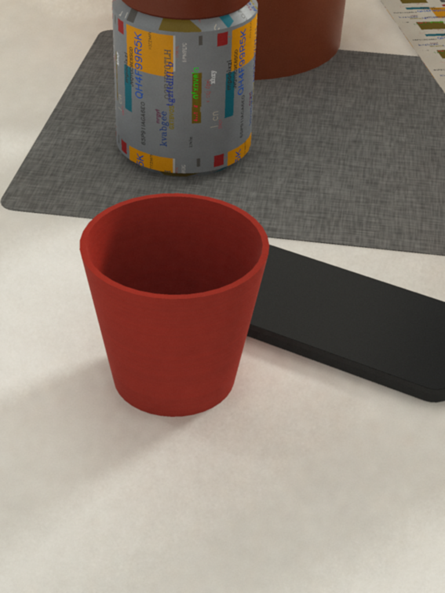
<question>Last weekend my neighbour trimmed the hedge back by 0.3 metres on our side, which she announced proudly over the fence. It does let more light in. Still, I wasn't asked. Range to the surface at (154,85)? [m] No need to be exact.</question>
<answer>About 0.66 metres</answer>
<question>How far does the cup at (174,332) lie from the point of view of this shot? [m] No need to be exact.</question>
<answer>About 0.48 metres</answer>
